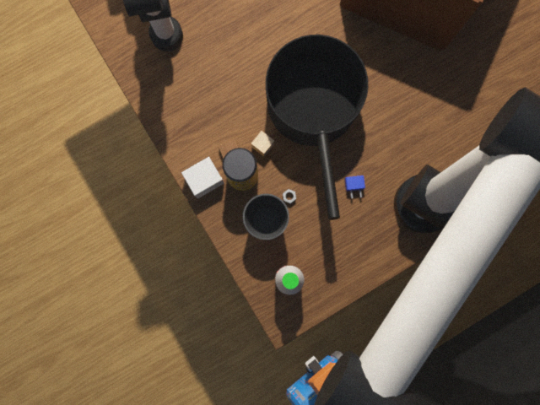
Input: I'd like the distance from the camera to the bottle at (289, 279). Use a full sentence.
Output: Measured from the camera, the bottle at (289, 279) is 38.5 inches away.
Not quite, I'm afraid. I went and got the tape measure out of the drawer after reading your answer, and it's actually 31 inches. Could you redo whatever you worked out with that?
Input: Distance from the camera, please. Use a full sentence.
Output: In camera coordinates, the bottle at (289, 279) has a depth of 31 inches.
